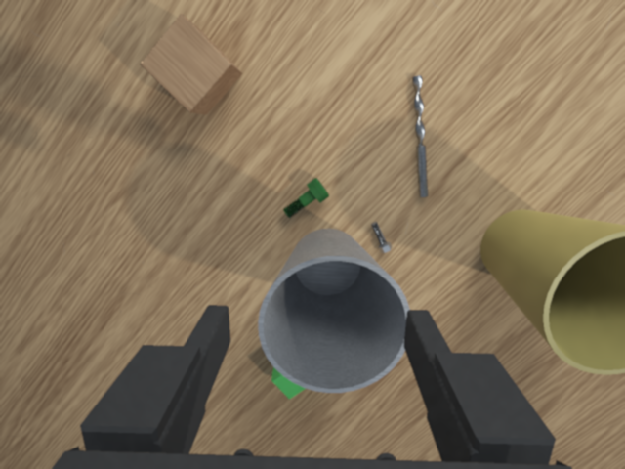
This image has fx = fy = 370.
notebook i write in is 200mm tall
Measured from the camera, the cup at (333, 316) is 298mm away.
